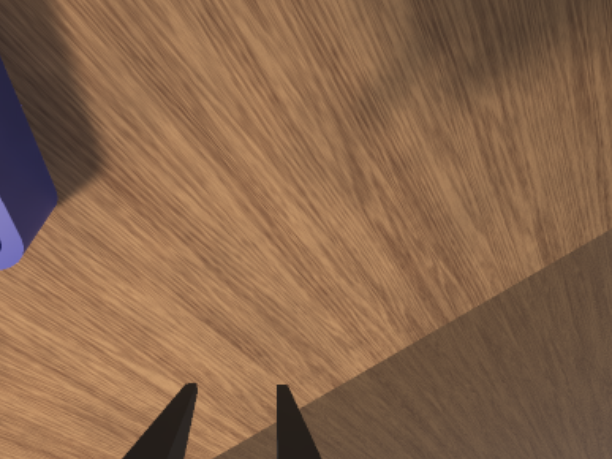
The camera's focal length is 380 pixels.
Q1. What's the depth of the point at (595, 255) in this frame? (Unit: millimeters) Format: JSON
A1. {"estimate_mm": 1673}

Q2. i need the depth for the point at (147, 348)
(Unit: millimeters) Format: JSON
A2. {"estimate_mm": 249}

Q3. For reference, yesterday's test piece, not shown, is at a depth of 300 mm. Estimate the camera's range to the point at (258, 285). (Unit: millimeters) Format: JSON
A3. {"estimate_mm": 243}

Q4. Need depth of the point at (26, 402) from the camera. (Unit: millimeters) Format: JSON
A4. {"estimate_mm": 248}

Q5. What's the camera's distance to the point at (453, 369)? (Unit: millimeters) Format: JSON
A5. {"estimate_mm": 1881}

